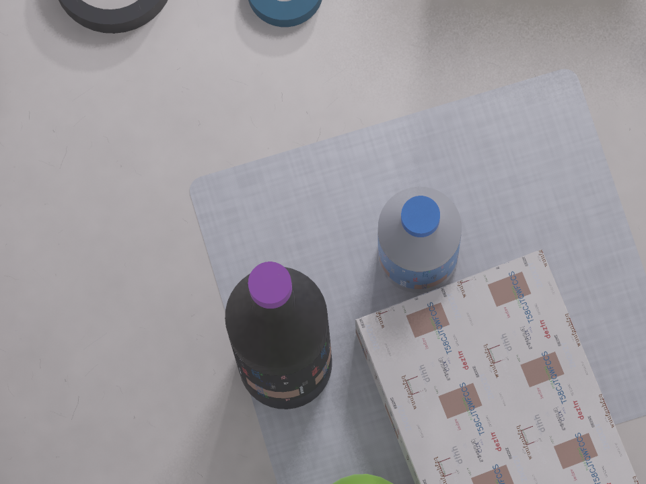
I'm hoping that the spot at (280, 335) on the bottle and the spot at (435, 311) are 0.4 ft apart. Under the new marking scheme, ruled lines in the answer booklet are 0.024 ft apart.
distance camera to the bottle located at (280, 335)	5.9 ft.
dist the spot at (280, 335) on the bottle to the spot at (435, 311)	0.7 ft.
